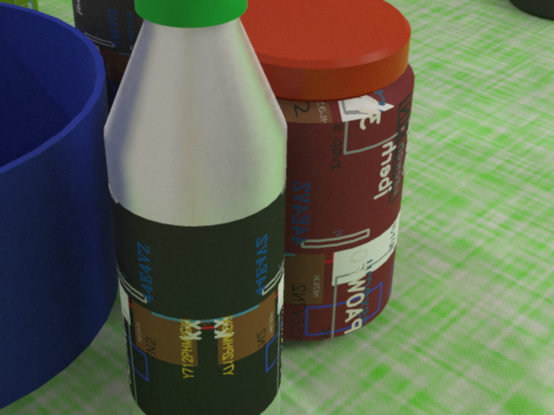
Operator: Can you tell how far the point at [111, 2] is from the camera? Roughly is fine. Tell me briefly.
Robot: 38 cm, roughly.
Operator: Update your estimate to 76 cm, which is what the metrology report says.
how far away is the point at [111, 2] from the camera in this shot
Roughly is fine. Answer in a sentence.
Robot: It's 76 cm, as stated.
